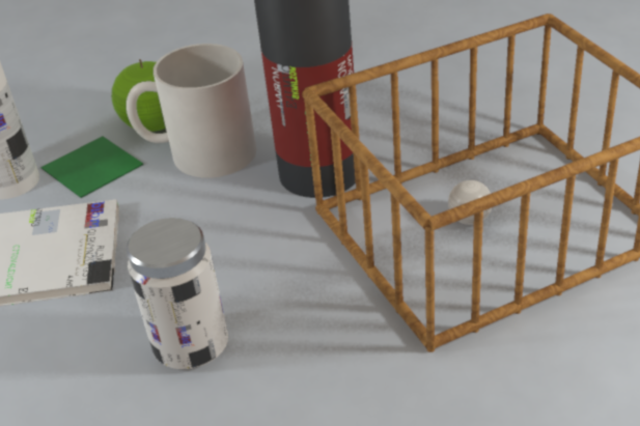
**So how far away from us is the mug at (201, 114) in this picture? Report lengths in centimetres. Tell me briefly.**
Roughly 96.7 cm.

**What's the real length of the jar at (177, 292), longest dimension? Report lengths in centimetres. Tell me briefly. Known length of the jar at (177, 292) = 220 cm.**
That 220 cm doesn't fit this picture. I'd estimate 13 cm.

